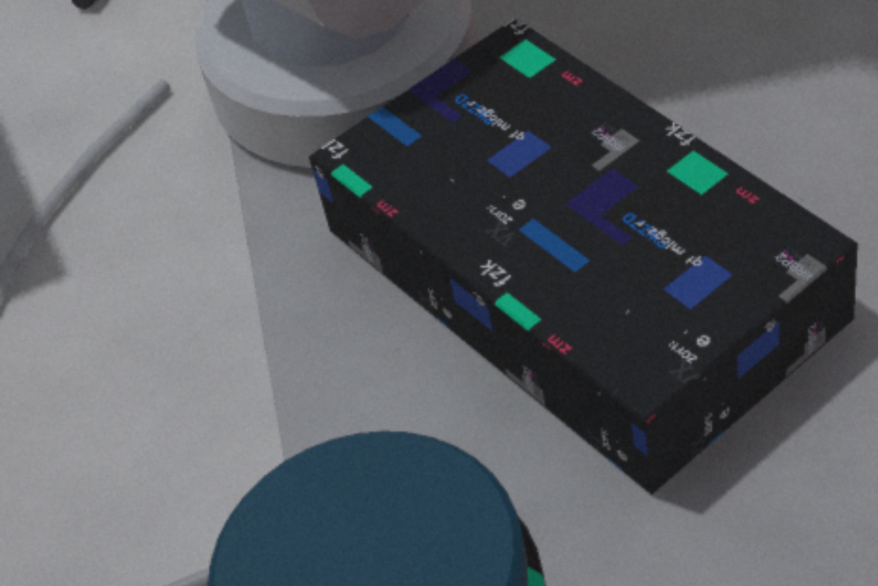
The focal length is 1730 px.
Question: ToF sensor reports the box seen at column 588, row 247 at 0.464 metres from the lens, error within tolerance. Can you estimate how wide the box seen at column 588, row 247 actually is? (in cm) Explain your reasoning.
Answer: Distance ≈ 46.4 cm (given)
Endpoints: (483, 356), (675, 122)
Apparent span = √((675 - 483)² + (356 - 122)²) = 303 px
Real span = distance × apparent span / focal length = 46.4 × 303 / 1730 = 8.1 cm
